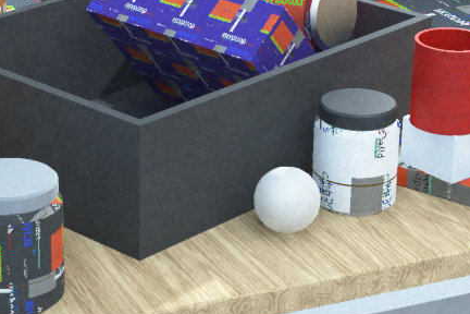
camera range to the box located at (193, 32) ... 1.49 m
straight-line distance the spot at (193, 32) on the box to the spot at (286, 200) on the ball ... 0.21 m
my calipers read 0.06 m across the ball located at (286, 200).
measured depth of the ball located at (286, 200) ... 1.48 m
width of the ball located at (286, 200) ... 0.06 m
